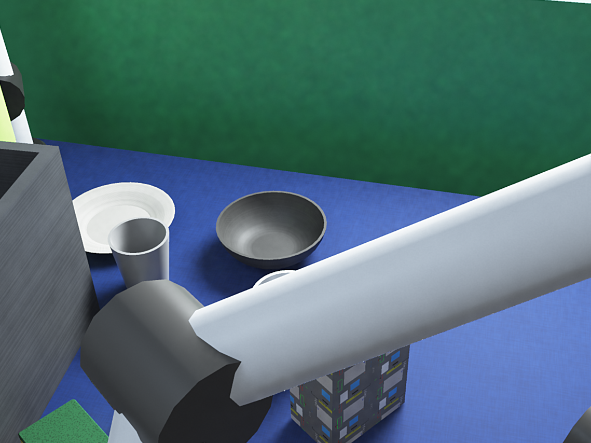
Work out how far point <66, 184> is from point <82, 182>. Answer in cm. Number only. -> 32
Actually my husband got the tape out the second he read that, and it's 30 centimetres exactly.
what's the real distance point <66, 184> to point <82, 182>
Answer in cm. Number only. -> 30
